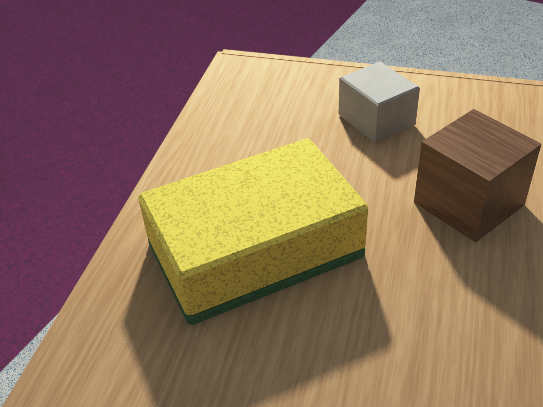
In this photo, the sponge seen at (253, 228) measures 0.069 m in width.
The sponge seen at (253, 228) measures 0.069 m across.
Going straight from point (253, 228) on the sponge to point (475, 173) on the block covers 0.11 m.
